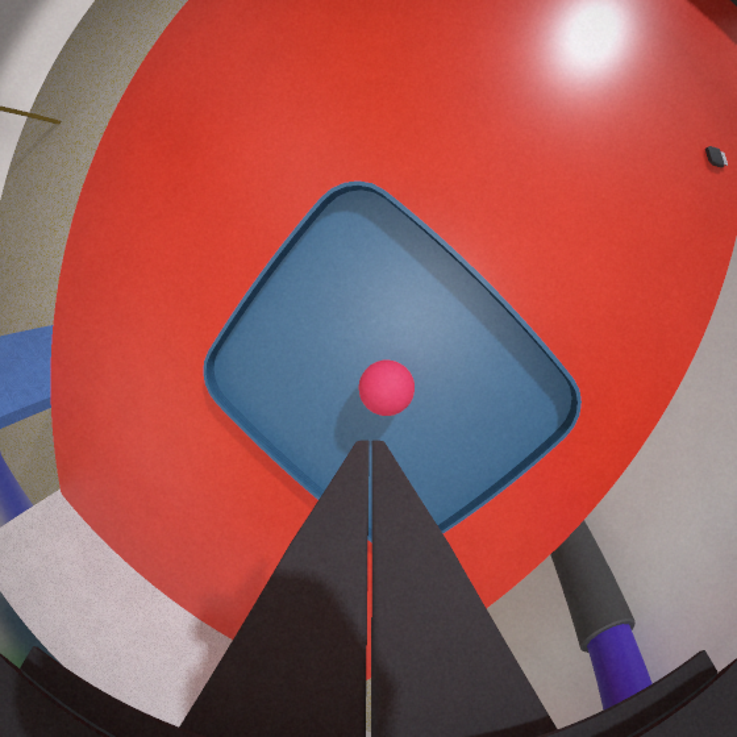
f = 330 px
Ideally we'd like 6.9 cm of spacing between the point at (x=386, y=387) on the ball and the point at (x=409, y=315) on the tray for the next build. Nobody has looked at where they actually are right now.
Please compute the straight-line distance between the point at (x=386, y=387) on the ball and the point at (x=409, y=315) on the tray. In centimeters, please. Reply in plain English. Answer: As the crow flies, the point at (x=386, y=387) on the ball to the point at (x=409, y=315) on the tray is 6 cm.
